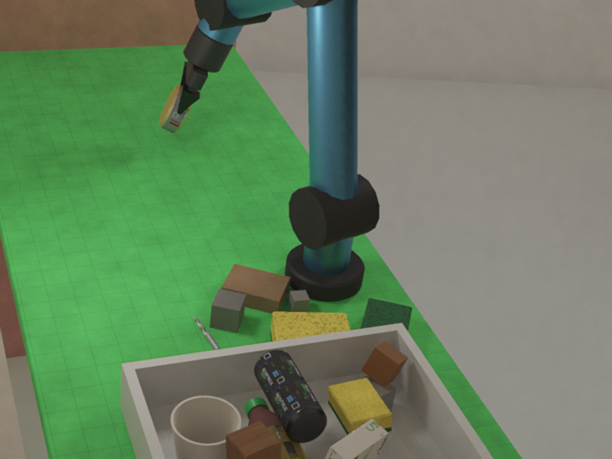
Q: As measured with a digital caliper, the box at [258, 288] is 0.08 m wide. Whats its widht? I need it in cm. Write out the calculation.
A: Real size = 8.0 cm, as given
There's nothing to calculate: the width is 8.0 cm.
